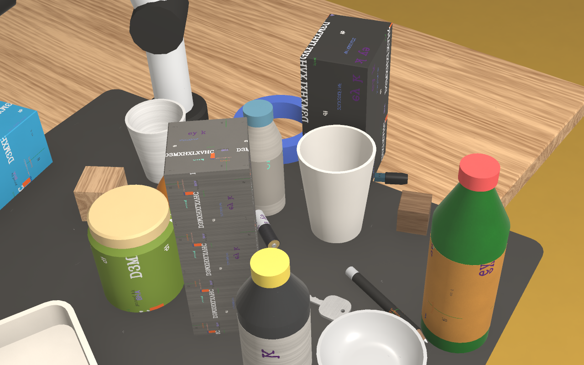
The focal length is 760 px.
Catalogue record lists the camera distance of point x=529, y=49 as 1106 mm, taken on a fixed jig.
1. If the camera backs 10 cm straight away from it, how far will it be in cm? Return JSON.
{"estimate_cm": 120.6}
